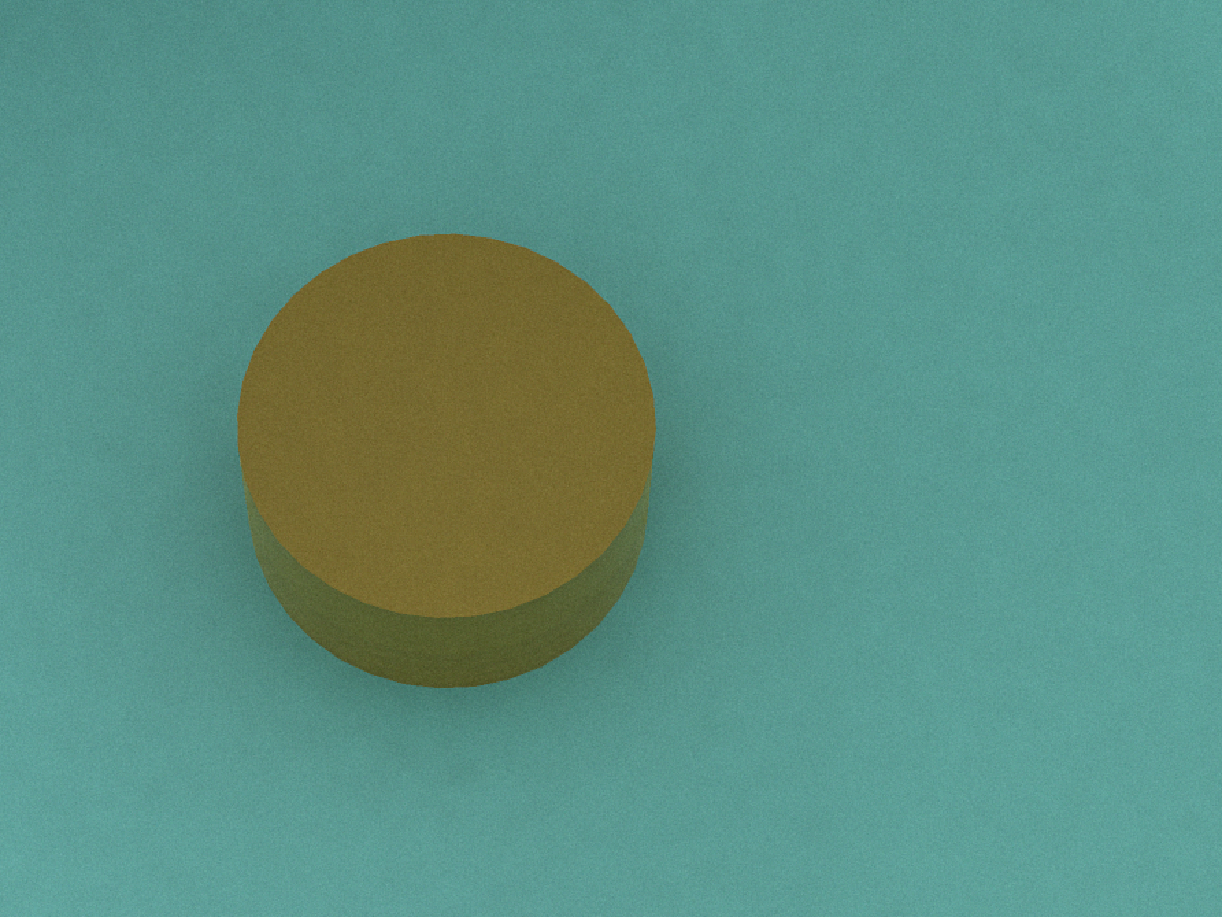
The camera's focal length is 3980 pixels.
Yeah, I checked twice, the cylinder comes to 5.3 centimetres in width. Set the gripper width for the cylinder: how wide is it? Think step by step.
Real size = 5.3 cm (your figure)
There's nothing to calculate: the width is 5.3 cm.
